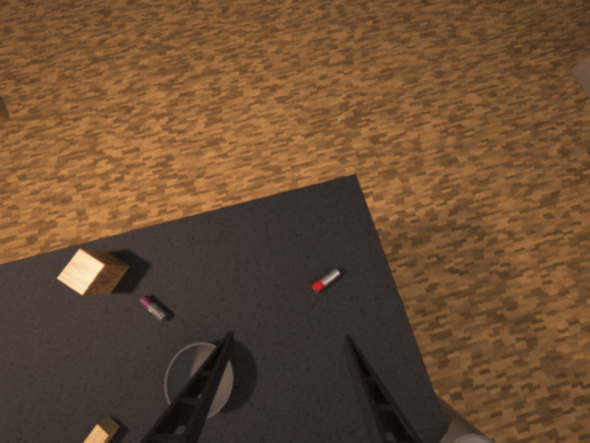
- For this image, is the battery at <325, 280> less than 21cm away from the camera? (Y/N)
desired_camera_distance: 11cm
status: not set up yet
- N
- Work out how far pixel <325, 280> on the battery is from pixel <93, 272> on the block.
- around 35.9cm
